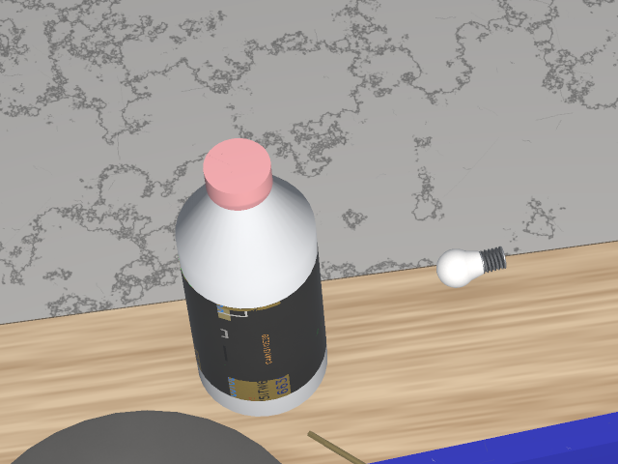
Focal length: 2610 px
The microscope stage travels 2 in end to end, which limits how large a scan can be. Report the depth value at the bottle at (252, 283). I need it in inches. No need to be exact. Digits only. 46
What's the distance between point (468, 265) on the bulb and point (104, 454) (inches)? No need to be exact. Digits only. 8
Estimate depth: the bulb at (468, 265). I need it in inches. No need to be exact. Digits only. 51
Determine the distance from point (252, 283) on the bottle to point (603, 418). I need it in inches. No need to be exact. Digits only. 9
